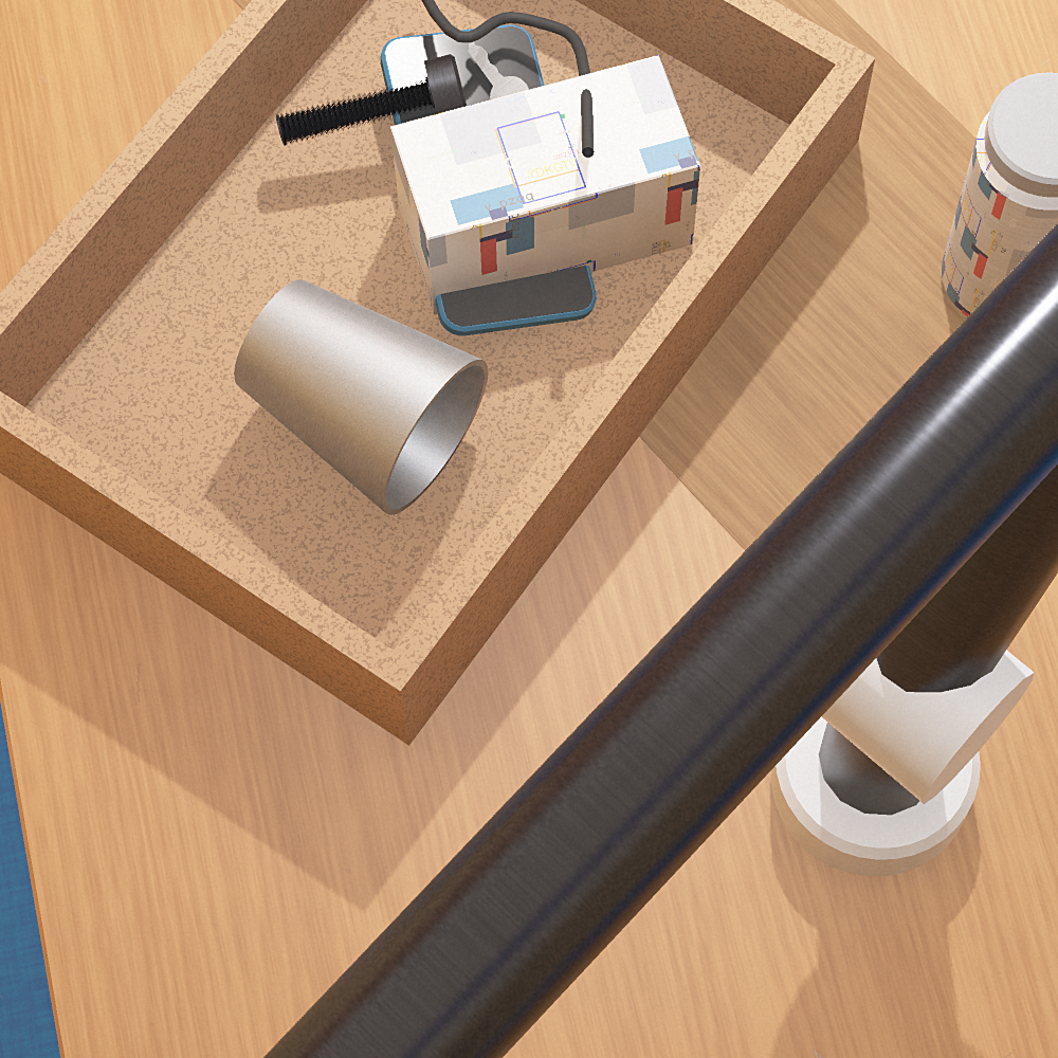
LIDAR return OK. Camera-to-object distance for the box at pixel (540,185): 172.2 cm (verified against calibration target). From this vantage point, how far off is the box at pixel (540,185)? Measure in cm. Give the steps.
Depth = 172.2 cm (your figure)
No estimate is needed, so the answer is 172.2 cm.
